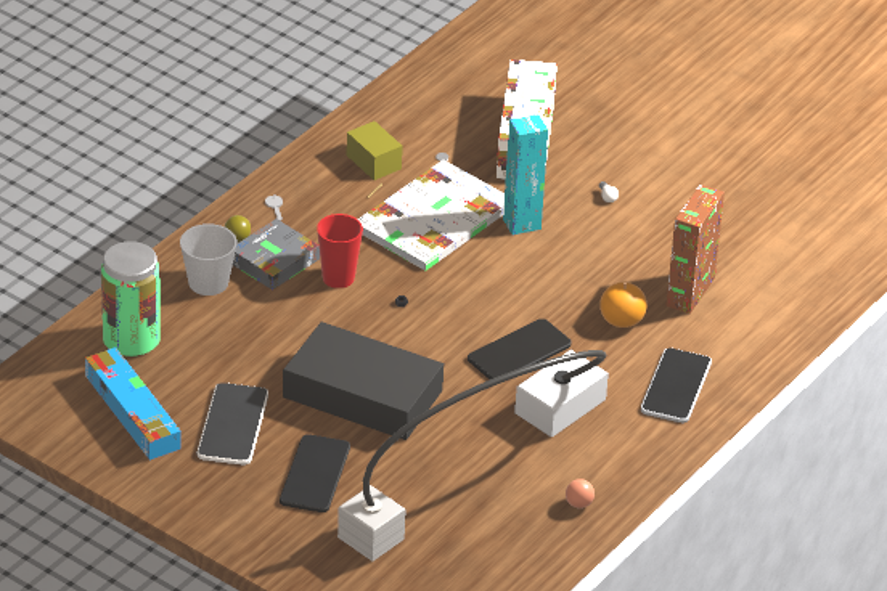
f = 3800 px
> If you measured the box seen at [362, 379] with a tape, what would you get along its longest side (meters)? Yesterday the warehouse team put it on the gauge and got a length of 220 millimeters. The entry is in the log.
It's 0.22 m long.
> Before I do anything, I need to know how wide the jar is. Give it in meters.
0.08 m
